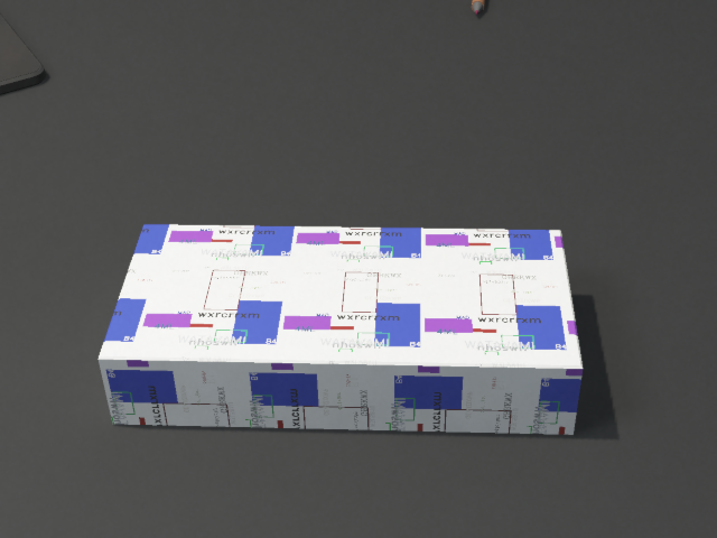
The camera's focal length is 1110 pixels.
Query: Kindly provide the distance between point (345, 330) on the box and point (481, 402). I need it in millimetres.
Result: 58 mm.
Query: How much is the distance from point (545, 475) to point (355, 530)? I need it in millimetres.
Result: 74 mm.
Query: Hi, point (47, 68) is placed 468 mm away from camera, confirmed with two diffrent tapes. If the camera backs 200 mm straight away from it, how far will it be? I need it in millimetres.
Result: 668 mm.
